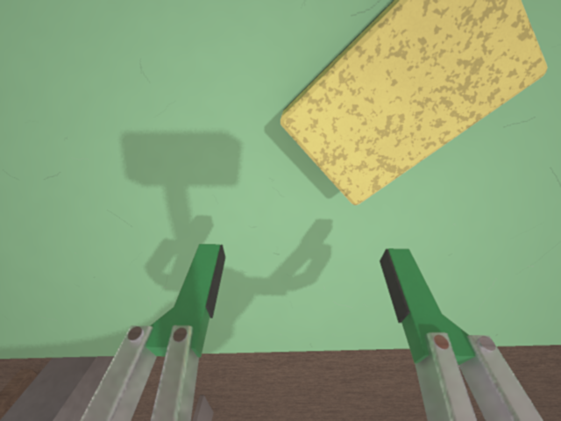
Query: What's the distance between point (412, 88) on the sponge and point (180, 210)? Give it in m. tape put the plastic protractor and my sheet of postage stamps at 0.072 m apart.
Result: 0.161 m
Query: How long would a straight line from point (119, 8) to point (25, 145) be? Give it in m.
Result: 0.113 m
